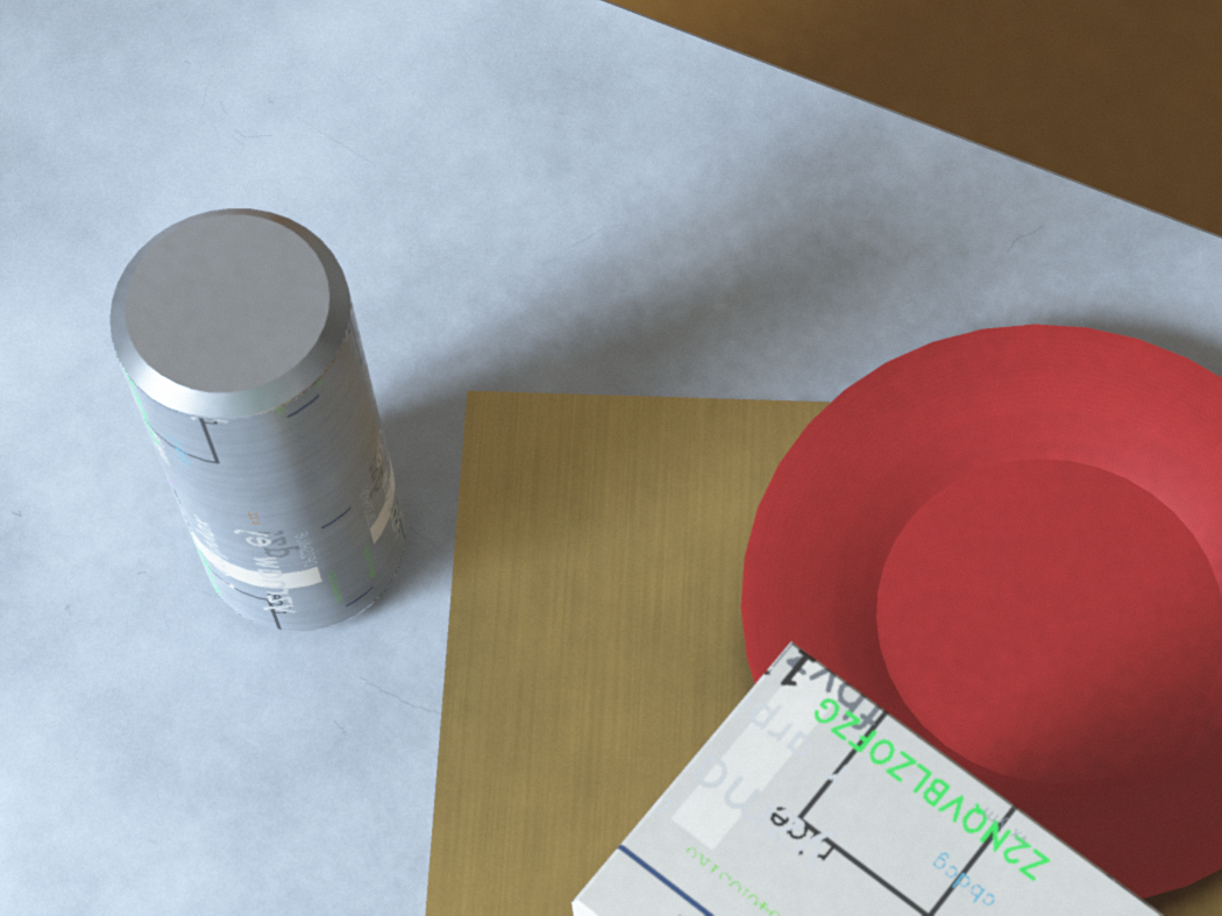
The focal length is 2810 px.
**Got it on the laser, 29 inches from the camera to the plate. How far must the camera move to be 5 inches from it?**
24 inches

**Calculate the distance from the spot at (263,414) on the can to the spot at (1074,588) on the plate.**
9 inches

